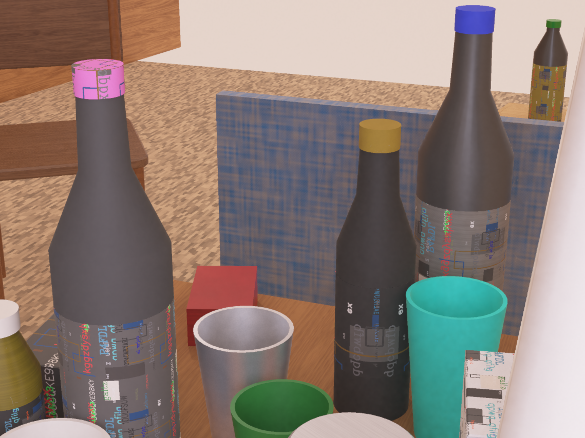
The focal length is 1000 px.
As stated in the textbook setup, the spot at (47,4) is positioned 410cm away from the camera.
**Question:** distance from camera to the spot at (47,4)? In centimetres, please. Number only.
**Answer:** 410

